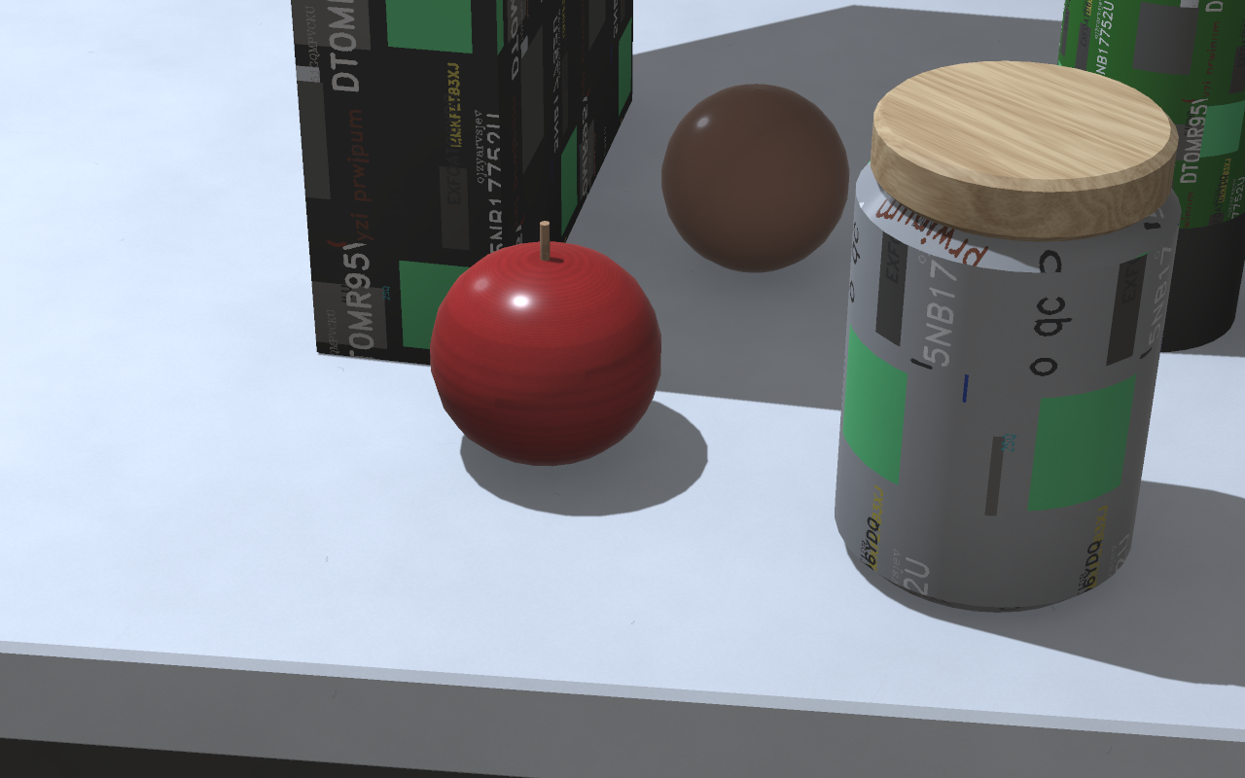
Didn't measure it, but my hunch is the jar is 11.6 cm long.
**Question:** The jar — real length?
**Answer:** 13 cm

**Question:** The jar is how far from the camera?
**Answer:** 49.8 cm

